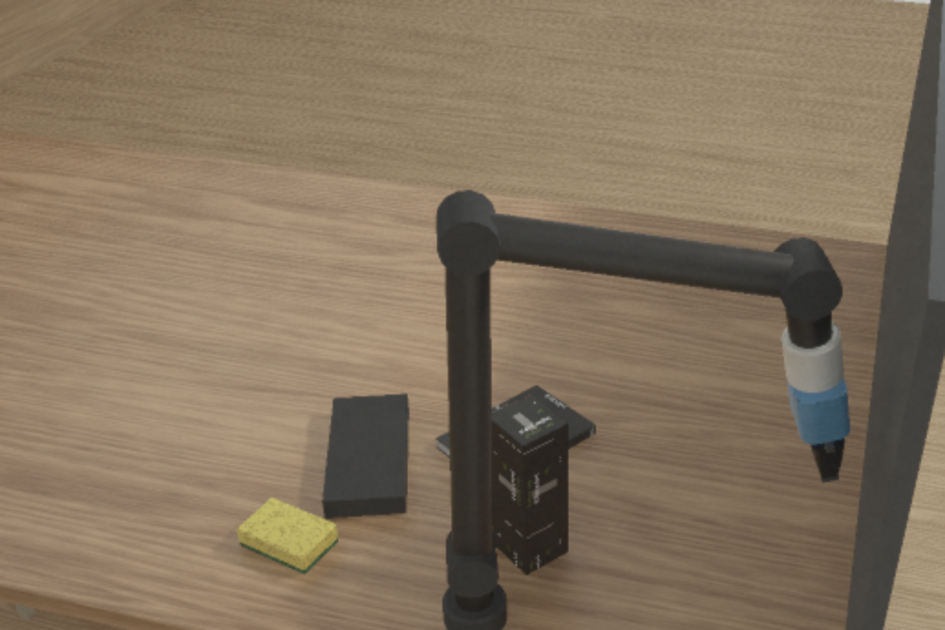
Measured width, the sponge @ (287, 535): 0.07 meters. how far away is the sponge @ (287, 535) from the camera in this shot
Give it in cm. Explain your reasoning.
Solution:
Actual size ≈ 7.0 cm (as stated)
Edge pixels: (276, 561), (299, 509)
Size in the image = sqrt((299 - 276)^2 + (561 - 509)^2) = 57 px
Focal length ≈ 1200 px
Distance from the camera = focal length * actual size / size in the image = 1200 * 7.0 / 57 = 147.4 cm
